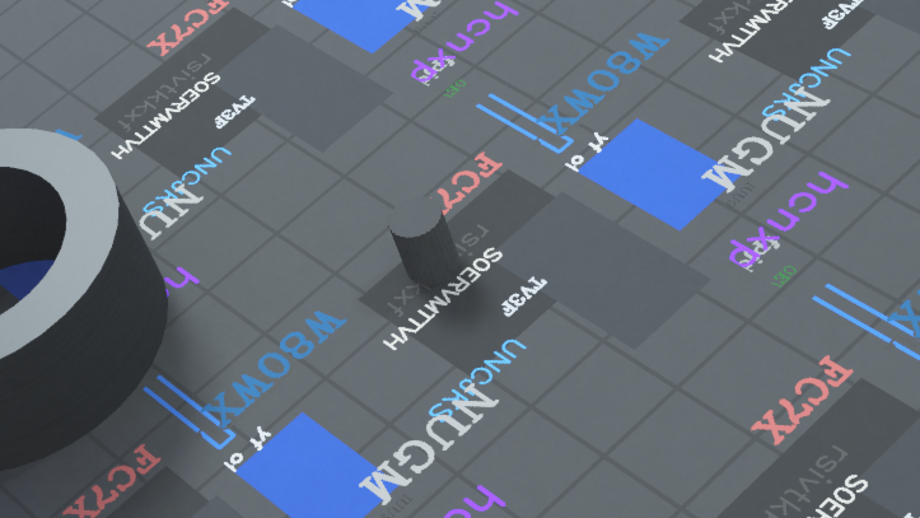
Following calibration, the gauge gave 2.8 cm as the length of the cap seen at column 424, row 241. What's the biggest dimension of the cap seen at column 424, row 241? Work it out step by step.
Actual size = 2.8 cm, as given
No estimate is needed, so the answer is 2.8 cm.
